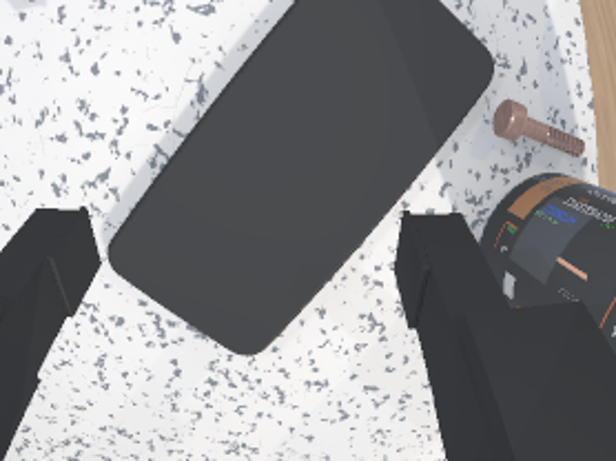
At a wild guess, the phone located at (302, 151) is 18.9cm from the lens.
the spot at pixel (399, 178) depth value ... 16.6cm
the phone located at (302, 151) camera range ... 15.8cm
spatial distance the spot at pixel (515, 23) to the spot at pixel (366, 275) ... 11.8cm
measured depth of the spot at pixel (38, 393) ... 18.9cm
